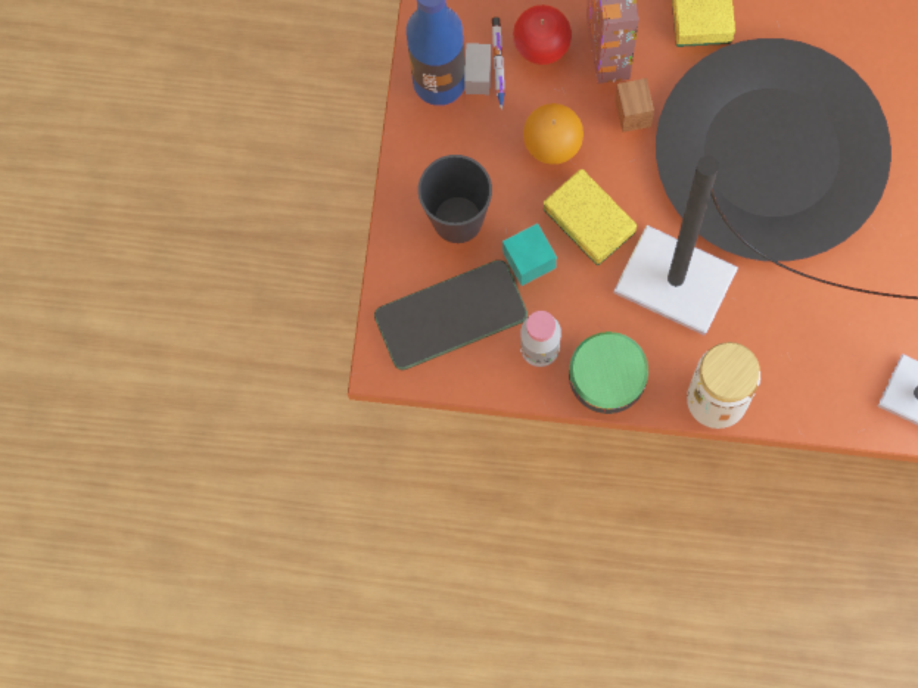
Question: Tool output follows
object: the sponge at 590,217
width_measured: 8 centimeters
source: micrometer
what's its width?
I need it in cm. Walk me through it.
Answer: True size = 8.0 cm (given)
No estimate is needed, so the answer is 8.0 cm.
